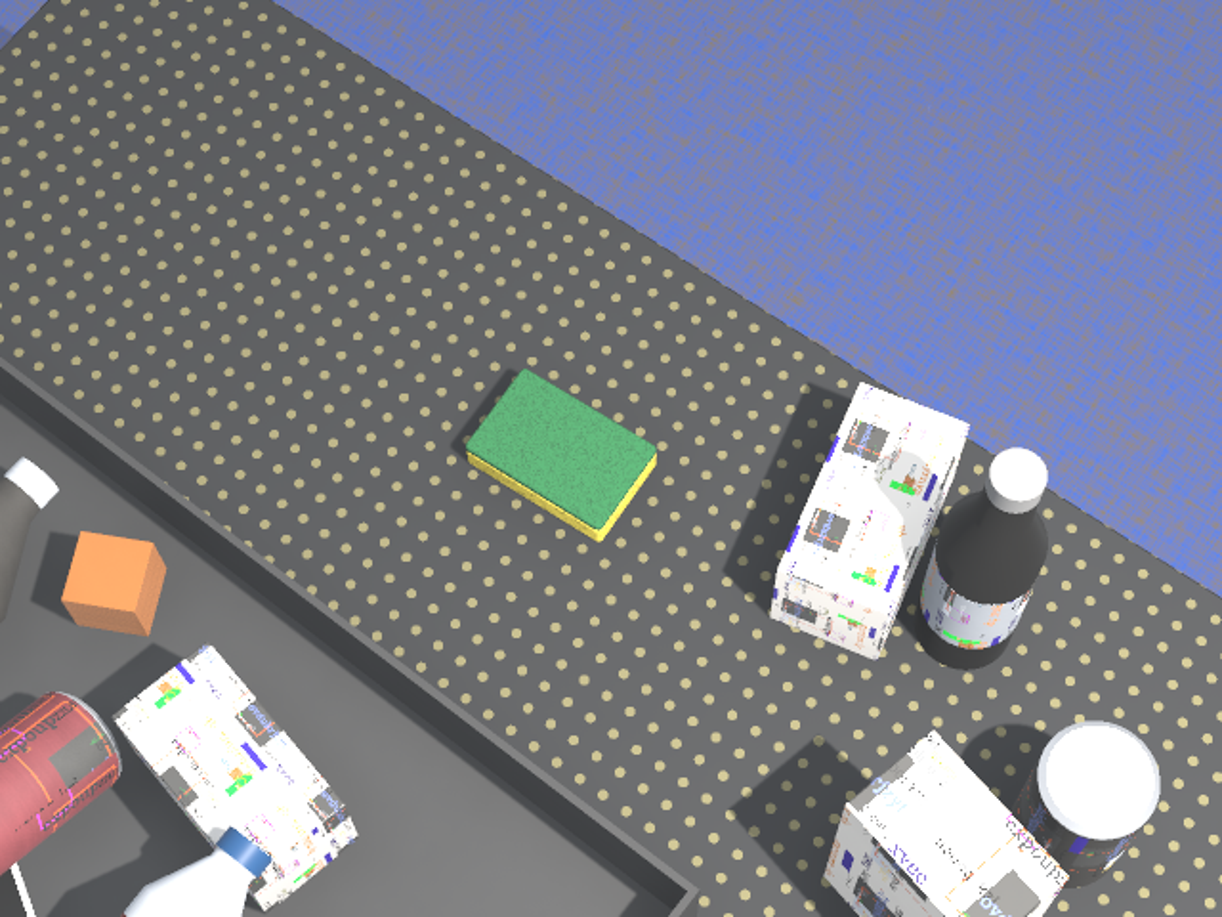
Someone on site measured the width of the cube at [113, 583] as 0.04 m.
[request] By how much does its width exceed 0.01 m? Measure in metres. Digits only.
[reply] 0.03
